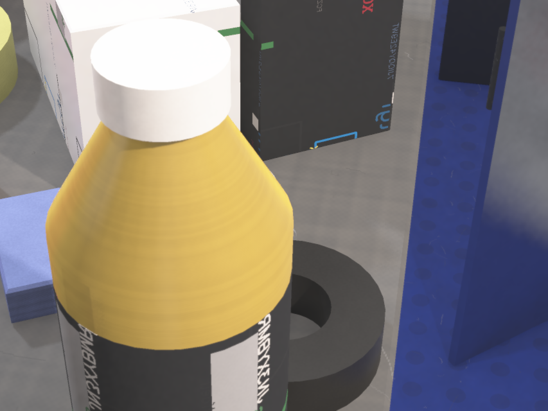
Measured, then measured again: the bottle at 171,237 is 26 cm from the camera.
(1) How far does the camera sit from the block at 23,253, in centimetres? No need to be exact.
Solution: 43 cm
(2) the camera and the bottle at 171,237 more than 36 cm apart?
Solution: no
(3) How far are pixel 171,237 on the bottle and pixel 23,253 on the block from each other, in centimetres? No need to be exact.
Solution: 18 cm
